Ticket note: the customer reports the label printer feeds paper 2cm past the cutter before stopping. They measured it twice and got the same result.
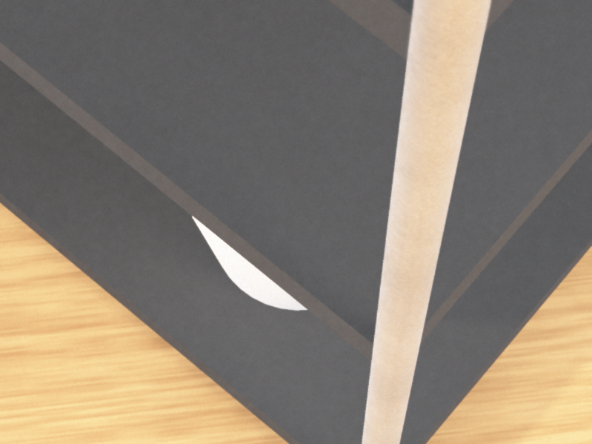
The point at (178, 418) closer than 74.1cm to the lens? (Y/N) Y
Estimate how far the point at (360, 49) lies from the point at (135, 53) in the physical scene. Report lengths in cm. 5.5cm
